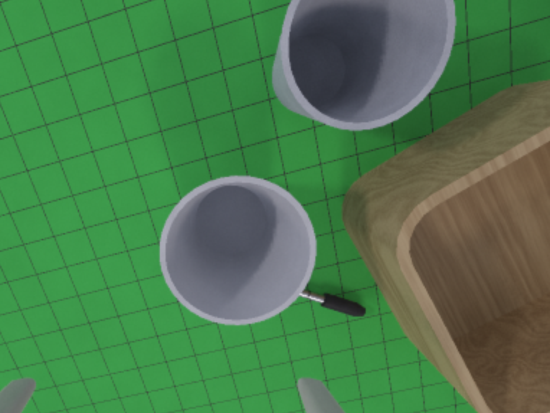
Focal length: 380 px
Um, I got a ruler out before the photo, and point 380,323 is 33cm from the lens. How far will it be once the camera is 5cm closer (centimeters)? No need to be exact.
28
